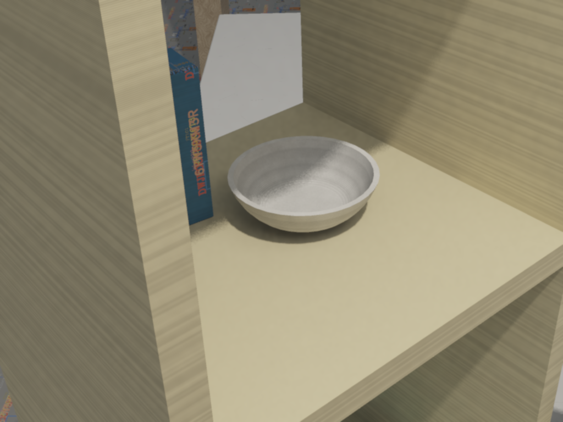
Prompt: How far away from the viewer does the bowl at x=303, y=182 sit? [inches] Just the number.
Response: 18.1

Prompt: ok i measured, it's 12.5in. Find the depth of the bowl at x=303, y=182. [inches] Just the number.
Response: 12.5

